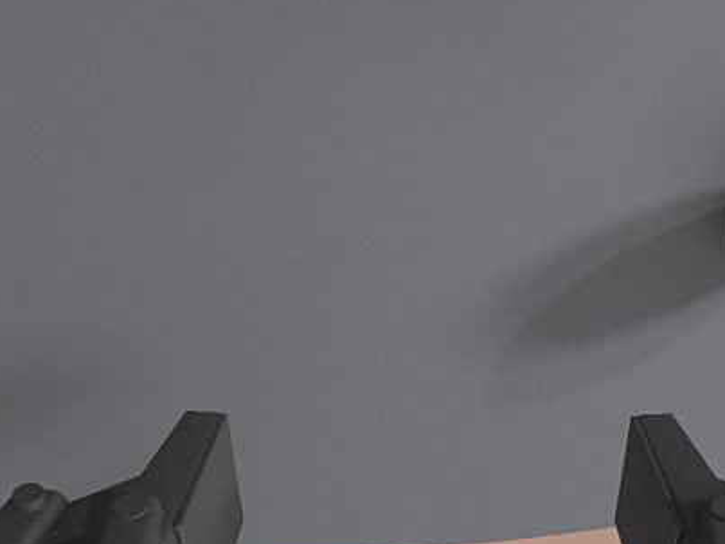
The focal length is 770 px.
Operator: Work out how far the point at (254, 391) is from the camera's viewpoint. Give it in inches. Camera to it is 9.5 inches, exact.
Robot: 9.5
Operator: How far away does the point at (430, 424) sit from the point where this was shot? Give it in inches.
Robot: 10
